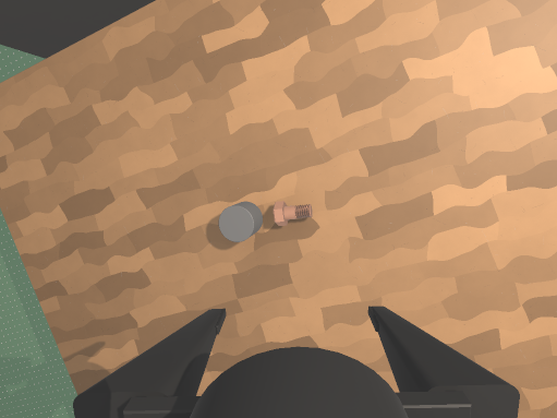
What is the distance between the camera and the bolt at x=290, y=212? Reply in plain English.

Relative to the camera, the bolt at x=290, y=212 sits at a depth of 45.4 cm.

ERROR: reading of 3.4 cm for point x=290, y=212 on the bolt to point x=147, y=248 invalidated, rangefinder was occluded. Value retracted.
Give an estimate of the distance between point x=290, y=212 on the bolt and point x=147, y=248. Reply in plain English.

The segment joining point x=290, y=212 on the bolt and point x=147, y=248 has a length of 25.7 cm.

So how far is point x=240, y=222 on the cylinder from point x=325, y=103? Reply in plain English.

Measured in 3D, the distance from point x=240, y=222 on the cylinder to point x=325, y=103 is 20.4 cm.

